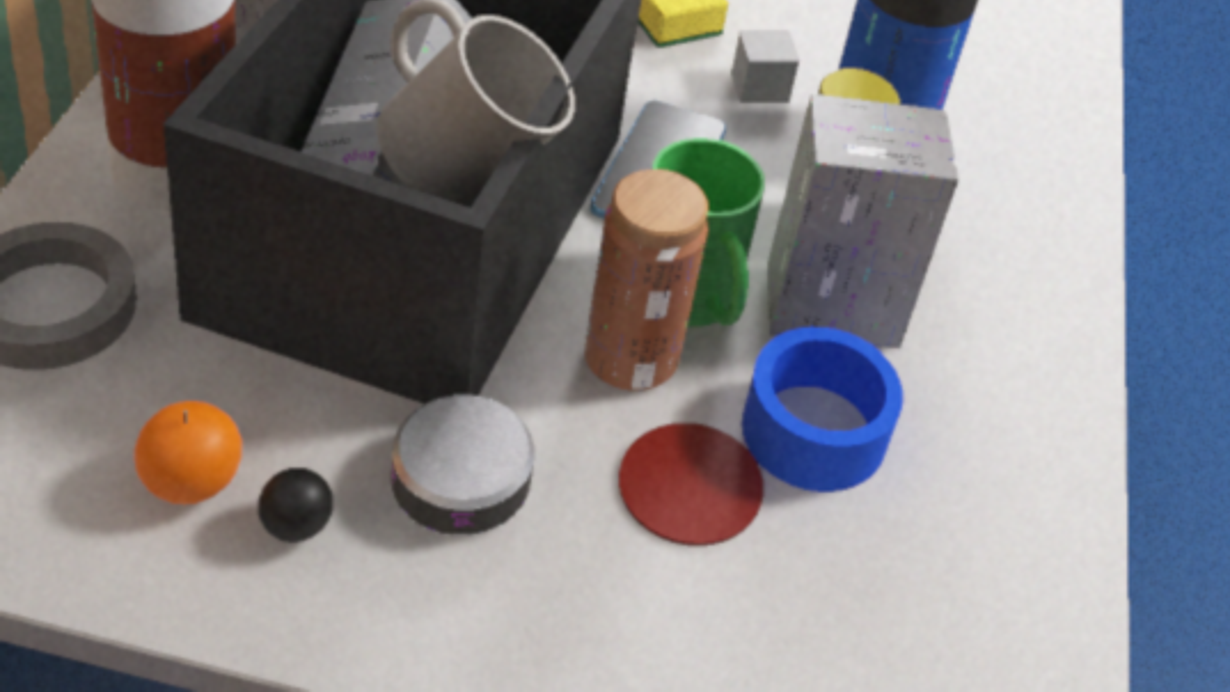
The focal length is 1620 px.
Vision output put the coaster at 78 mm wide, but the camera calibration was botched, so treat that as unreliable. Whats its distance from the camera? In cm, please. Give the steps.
Physical size ≈ 9.1 cm
Edge pixels: (621, 461), (758, 507)
Apparent size = √((758 - 621)² + (507 - 461)²) = 145 px
Distance from the camera = focal length × physical size / apparent size = 1620 × 9.1 / 145 = 101.7 cm
